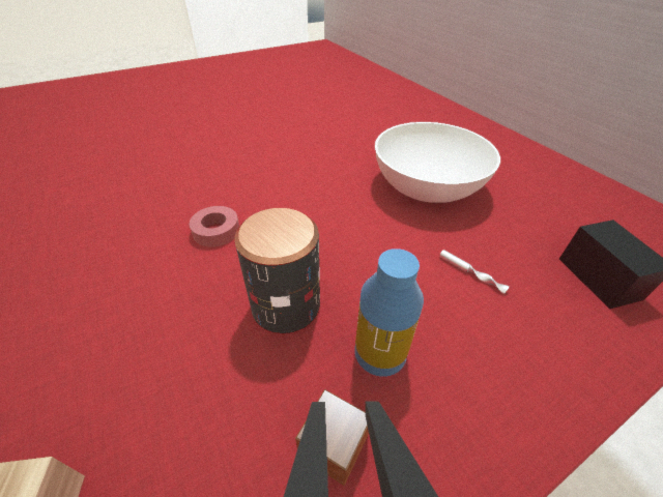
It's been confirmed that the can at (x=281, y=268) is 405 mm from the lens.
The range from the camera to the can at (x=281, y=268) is 405 mm.
